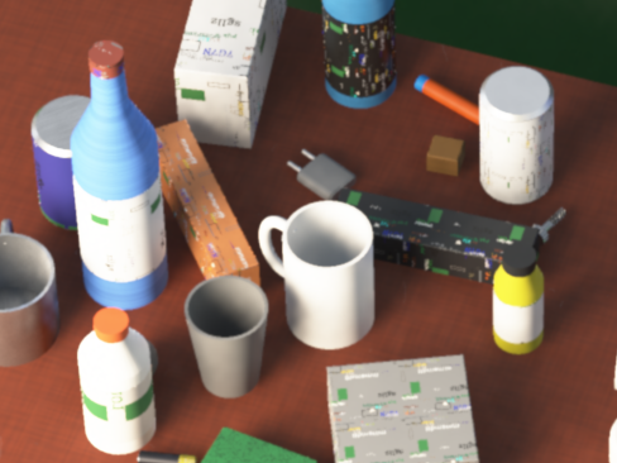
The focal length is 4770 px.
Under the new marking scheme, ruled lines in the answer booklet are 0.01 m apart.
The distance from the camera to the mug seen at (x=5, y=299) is 4.29 m.
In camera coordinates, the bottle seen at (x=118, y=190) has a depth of 4.15 m.
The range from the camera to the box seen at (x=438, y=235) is 4.28 m.
